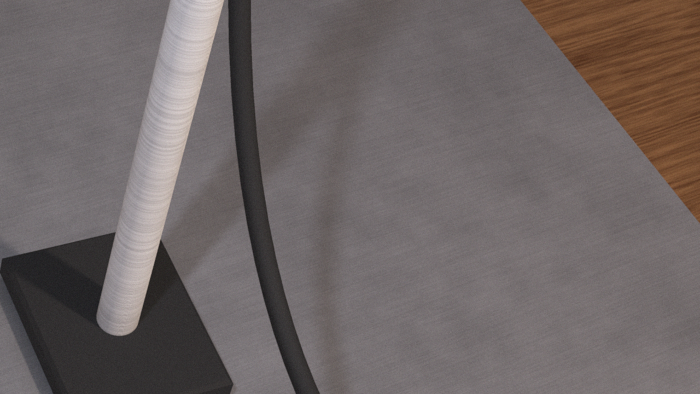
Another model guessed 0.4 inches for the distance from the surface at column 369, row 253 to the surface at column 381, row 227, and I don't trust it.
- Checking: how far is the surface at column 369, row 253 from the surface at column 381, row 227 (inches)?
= 0.8
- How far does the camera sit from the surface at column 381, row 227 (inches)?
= 37.1
